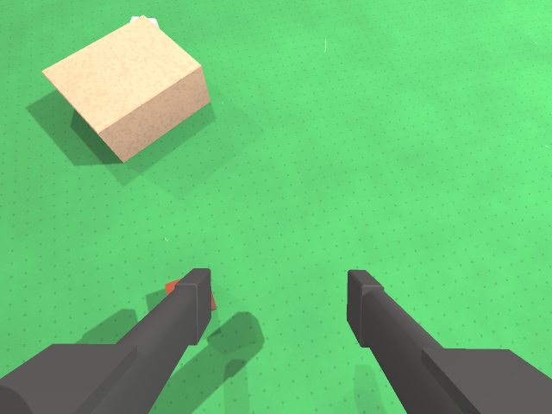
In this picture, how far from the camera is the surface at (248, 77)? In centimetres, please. Approx. 28.2 cm
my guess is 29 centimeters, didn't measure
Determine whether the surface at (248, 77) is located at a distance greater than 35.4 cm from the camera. No
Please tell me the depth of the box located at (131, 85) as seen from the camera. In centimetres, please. Approx. 22 cm
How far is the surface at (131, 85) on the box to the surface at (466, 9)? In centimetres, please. Approx. 36.8 cm
